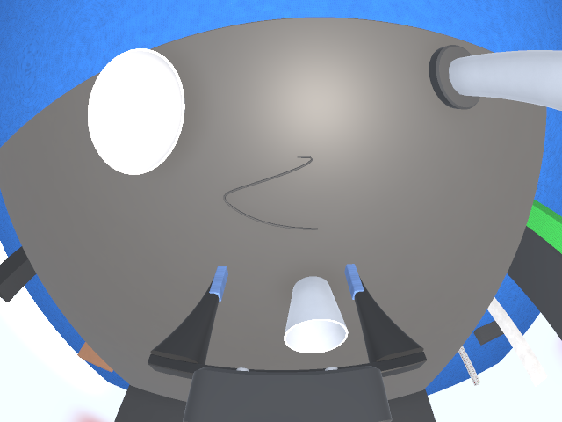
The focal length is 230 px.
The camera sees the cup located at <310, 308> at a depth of 278mm.
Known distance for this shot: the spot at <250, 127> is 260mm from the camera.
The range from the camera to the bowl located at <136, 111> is 245mm.
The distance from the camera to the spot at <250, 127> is 260mm.
